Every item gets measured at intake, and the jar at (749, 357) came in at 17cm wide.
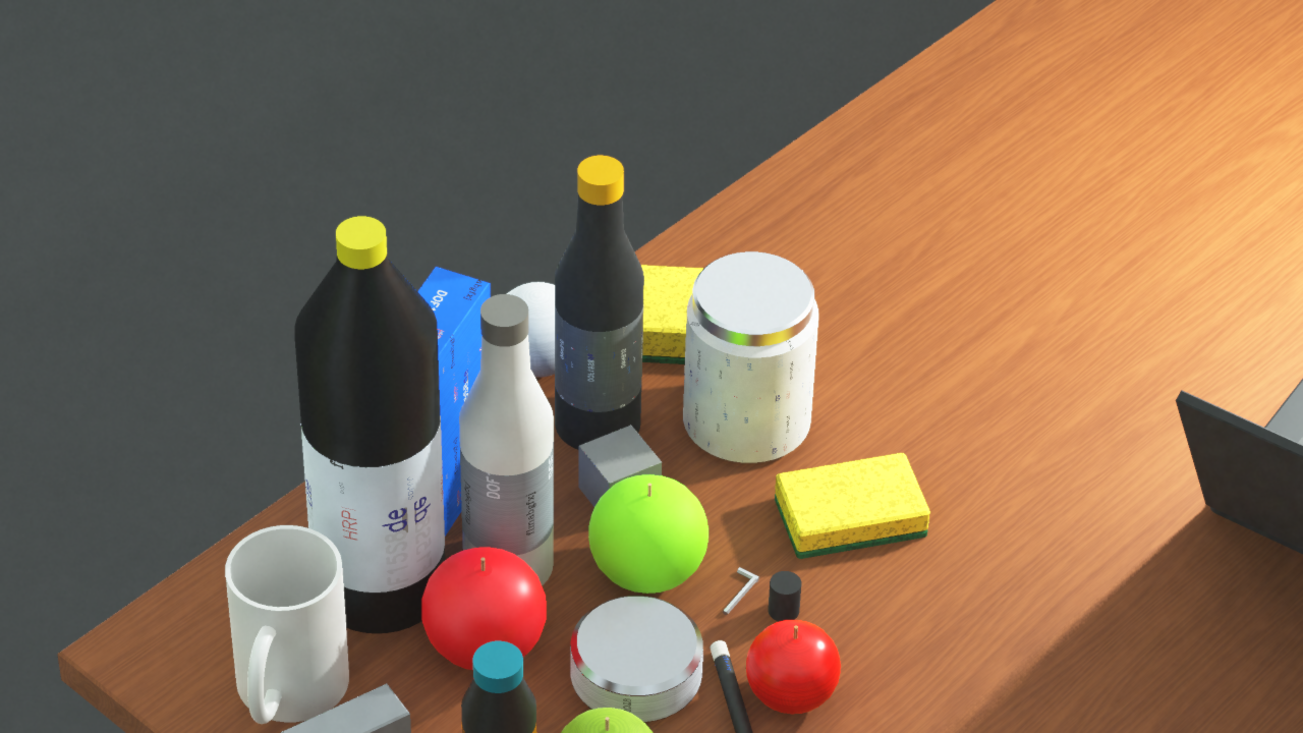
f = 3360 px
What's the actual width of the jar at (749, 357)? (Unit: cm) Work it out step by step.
Real size = 17.0 cm (as stated)
Answer: 17.0 cm
